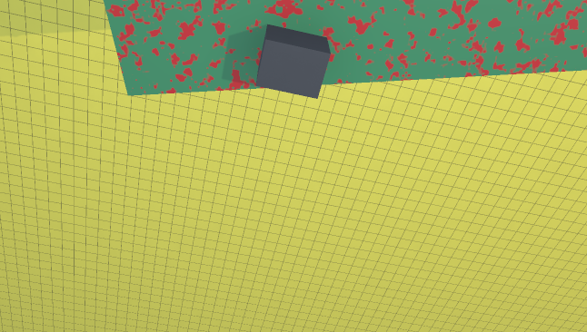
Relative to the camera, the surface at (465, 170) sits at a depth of 129.2 cm.
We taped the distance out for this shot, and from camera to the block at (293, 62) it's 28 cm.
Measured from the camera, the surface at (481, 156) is 126.6 cm away.
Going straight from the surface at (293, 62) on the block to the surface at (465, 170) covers 111.1 cm.
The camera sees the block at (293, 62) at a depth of 28 cm.
